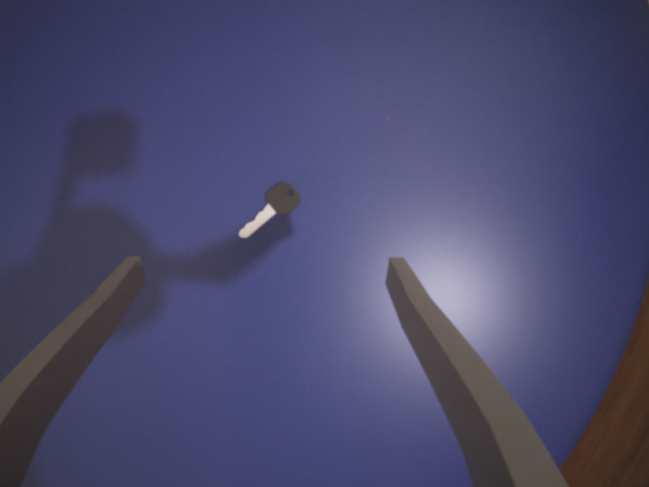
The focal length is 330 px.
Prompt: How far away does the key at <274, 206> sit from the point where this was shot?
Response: 21.5 cm

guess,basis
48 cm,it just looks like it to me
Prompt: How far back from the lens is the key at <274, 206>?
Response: 21.5 cm

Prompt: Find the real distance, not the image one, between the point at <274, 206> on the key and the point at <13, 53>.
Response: 36.2 cm

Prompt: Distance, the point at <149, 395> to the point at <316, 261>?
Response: 17.3 cm

